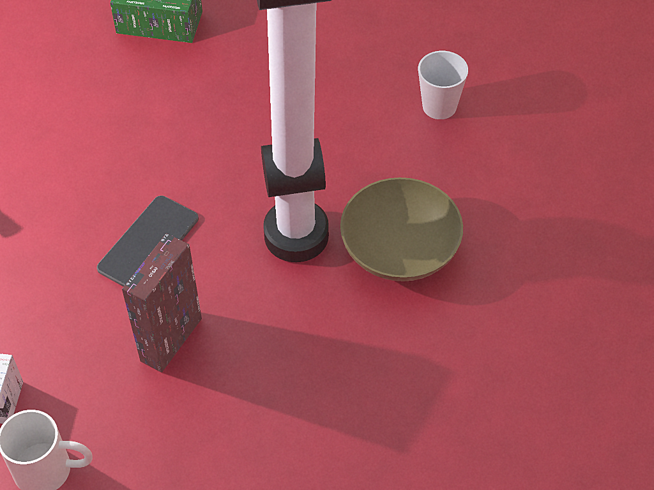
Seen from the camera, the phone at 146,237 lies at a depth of 1.87 meters.
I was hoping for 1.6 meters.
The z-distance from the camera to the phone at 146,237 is 1.87 meters.
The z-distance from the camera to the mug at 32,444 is 1.69 meters.
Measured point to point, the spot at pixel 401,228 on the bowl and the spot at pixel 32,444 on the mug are 0.59 meters apart.
